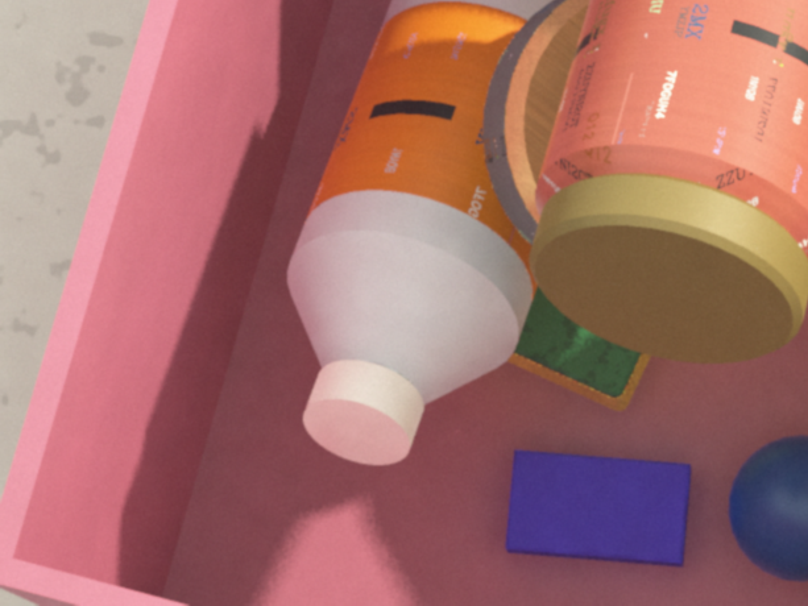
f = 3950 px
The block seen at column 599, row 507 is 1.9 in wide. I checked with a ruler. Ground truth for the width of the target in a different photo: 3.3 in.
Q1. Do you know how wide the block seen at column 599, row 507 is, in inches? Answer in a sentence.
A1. The physical width of the block seen at column 599, row 507 comes out to 1.9 in.

